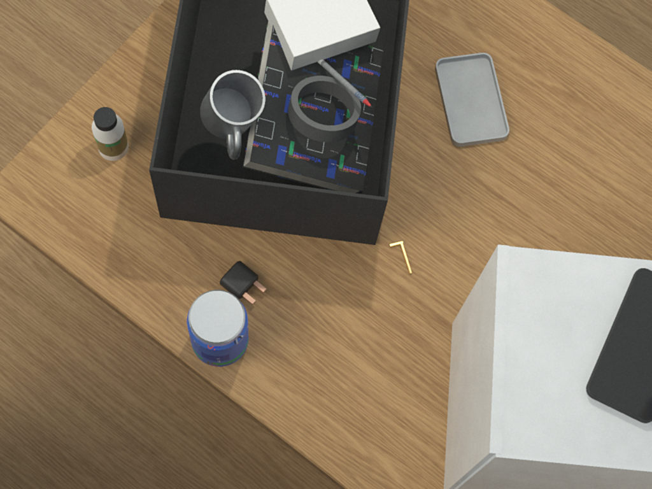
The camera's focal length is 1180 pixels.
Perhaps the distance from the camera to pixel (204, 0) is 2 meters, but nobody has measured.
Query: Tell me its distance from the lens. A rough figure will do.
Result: Estimated at 1.7 meters.
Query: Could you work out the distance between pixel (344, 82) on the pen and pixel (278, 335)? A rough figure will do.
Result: Around 0.3 meters, point to point.
